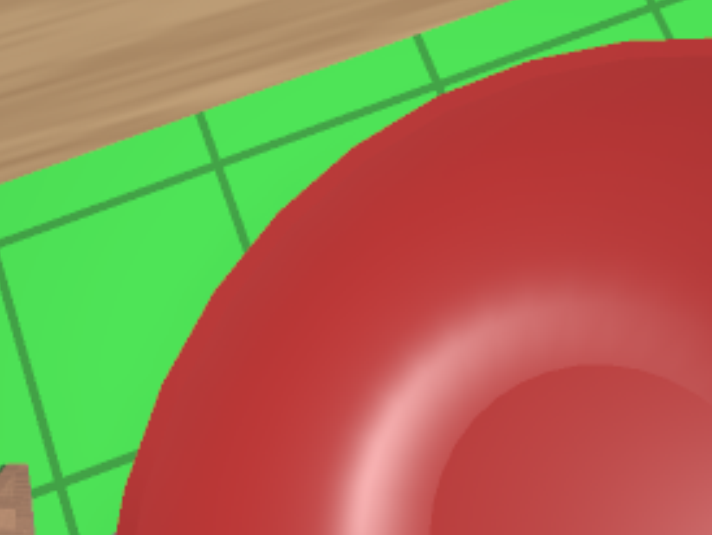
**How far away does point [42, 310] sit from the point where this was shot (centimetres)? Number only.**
15.2

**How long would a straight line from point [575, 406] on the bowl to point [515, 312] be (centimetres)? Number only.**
2.3

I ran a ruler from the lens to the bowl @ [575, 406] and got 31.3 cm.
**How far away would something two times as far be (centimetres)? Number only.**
62.6

